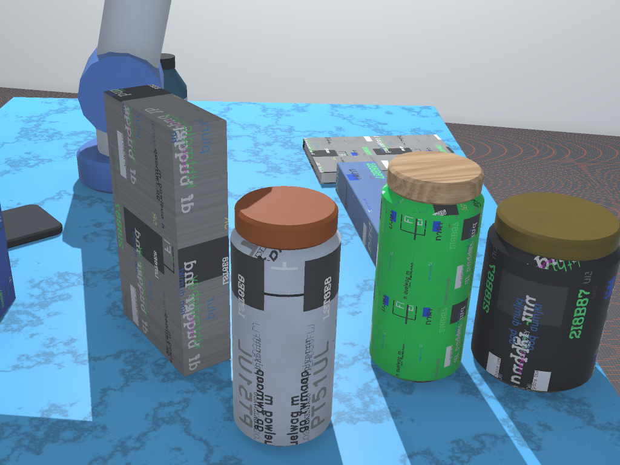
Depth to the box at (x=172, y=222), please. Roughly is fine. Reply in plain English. The box at (x=172, y=222) has a depth from the camera of 19 in.
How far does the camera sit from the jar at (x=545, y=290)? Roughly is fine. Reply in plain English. The depth of the jar at (x=545, y=290) is 19 in.
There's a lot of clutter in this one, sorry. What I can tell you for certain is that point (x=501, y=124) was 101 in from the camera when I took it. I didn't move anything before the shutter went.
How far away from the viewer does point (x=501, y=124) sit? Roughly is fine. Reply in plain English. The camera is separated from point (x=501, y=124) by 101 in.
